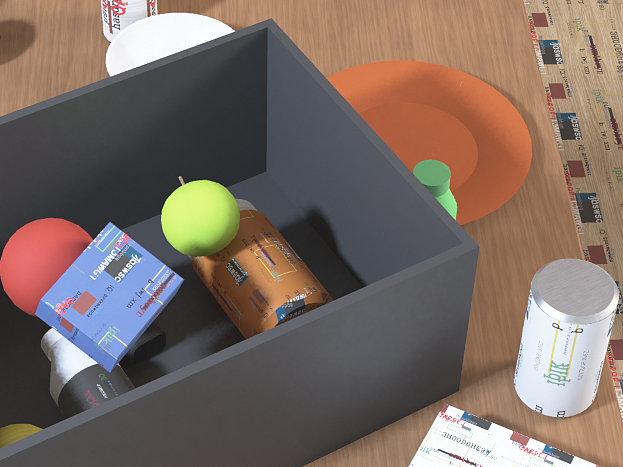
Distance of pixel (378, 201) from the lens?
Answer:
132.3 cm
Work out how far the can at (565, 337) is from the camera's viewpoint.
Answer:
125.3 cm
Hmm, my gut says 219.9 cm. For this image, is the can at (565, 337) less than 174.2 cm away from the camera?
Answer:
yes
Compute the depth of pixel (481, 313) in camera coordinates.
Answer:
140.1 cm
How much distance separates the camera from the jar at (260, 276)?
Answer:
132.2 cm
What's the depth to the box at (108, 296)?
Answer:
120.2 cm
